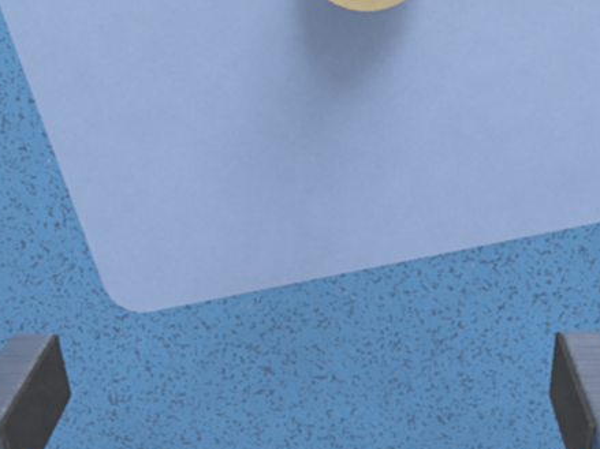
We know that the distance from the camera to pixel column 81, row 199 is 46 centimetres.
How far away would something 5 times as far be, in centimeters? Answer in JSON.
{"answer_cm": 230}
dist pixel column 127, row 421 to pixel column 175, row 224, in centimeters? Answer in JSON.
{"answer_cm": 14.4}
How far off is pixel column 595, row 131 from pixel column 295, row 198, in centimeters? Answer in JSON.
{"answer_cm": 17.2}
